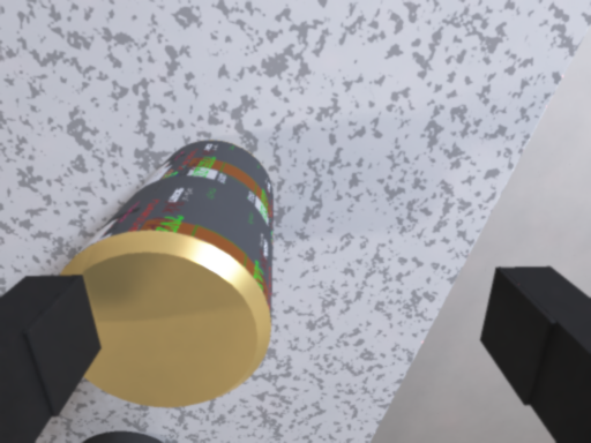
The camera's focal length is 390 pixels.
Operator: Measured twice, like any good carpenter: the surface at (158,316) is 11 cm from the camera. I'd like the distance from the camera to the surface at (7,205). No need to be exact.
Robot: It's 22 cm away.
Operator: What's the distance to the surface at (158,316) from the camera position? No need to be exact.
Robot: 11 cm, as you mentioned.
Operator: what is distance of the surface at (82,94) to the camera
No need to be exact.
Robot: That's 20 cm.
